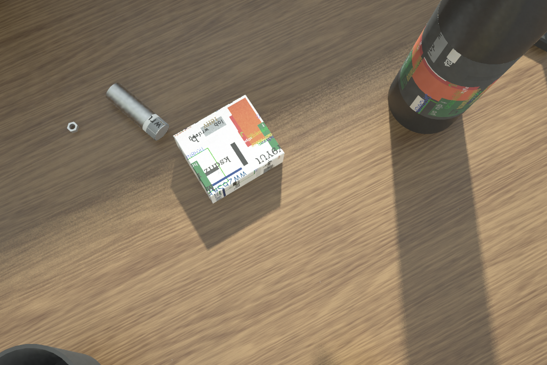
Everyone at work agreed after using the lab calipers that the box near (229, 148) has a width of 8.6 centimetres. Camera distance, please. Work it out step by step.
Actual size = 8.6 cm (from the question)
Edges: (192, 170), (266, 126)
Size in the image = √((266 - 192)² + (170 - 126)²) = 86 px
Focal length ≈ 510 px
Depth = focal length × actual size / size in the image = 510 × 8.6 / 86 = 51.0 cm
